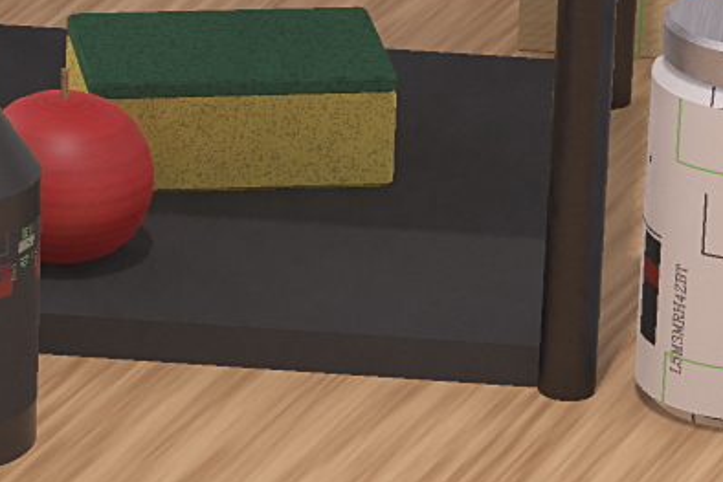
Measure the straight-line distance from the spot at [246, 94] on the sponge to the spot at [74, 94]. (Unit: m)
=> 0.08 m
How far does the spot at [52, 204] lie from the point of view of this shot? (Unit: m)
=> 2.11 m
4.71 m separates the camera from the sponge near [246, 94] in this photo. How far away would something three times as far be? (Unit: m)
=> 14.13 m
